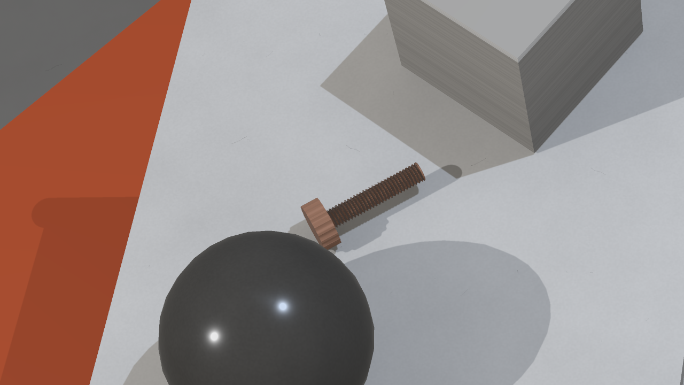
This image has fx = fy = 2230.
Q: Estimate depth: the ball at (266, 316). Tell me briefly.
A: Looks like 55.8 cm.
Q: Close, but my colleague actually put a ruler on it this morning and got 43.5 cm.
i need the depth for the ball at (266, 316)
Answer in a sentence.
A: No need to estimate: it's 43.5 cm.
